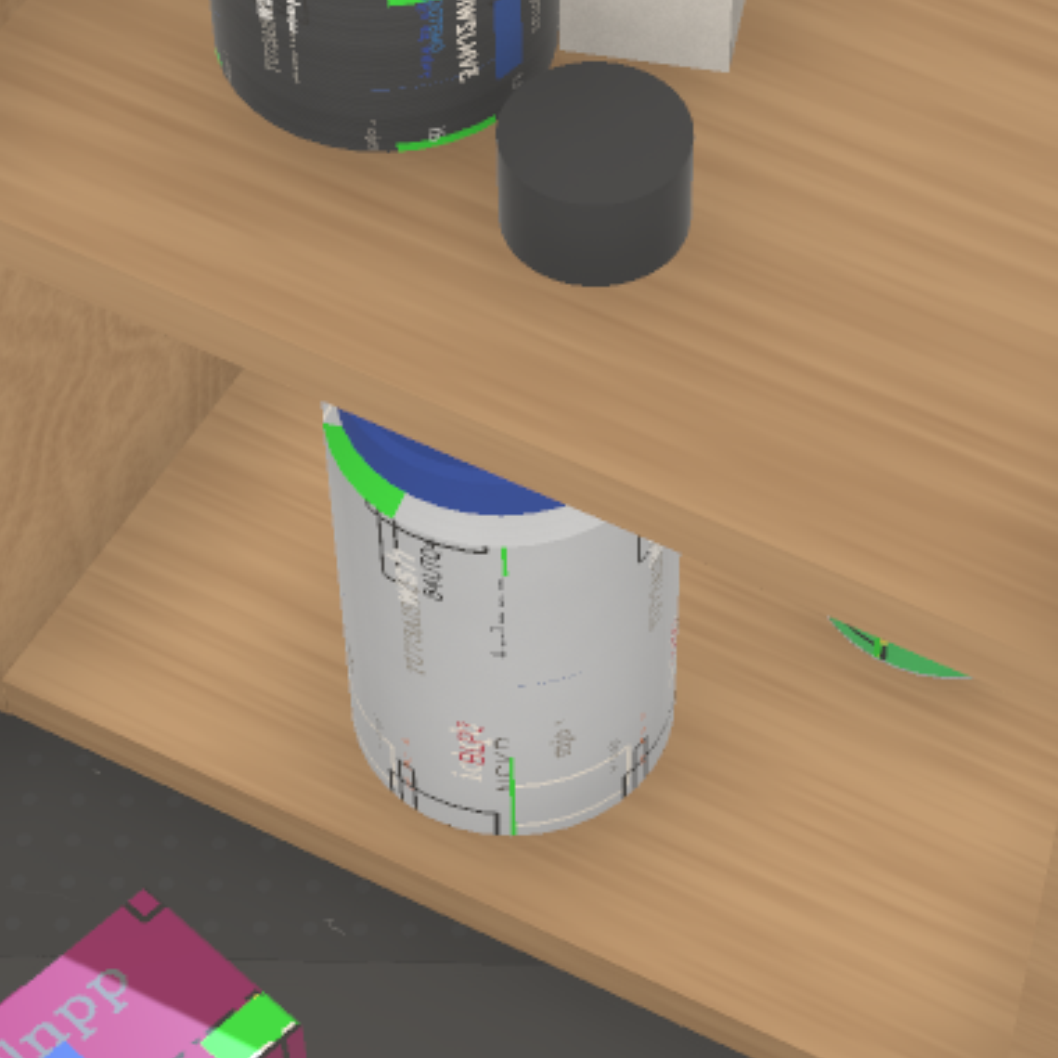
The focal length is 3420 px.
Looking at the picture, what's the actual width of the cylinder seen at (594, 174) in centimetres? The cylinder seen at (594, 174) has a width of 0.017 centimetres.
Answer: Roughly 3.9 centimetres. The 0.017 centimetres figure must have the wrong number or unit.
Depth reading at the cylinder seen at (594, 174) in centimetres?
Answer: Approximately 68.9 centimetres.
